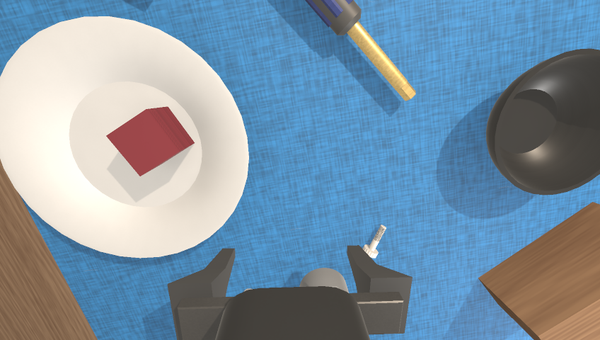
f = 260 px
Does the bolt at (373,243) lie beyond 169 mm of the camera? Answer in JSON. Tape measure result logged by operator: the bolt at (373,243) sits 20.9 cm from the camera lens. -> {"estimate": true}
